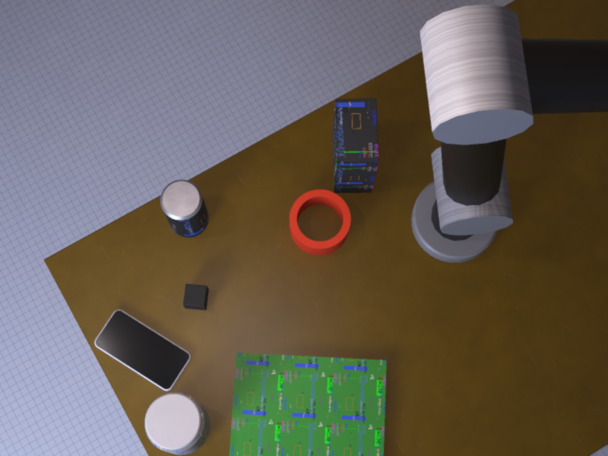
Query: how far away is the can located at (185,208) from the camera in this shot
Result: 159.9 cm
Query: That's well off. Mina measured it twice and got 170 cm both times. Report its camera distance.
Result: 170 cm
